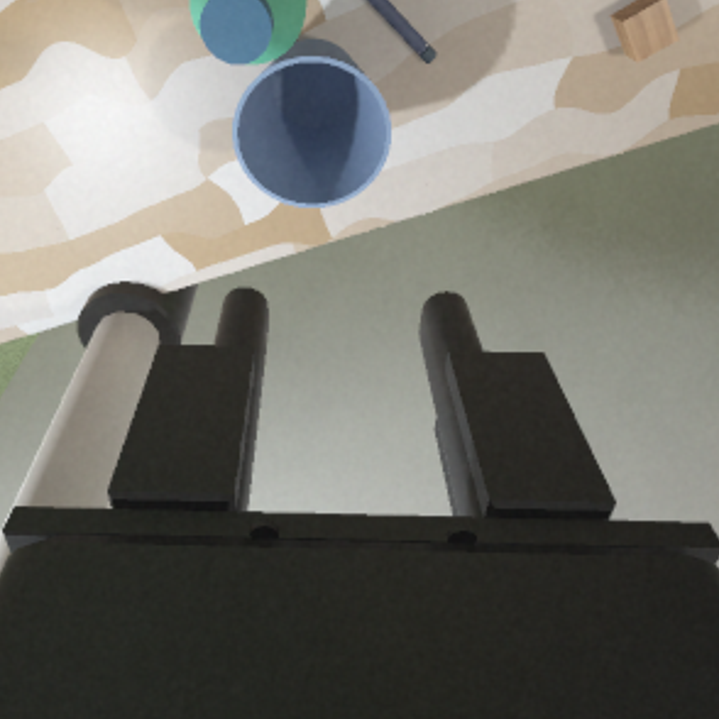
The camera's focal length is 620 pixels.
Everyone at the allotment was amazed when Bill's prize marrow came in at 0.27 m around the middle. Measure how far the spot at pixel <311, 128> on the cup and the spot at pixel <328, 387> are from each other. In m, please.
0.395
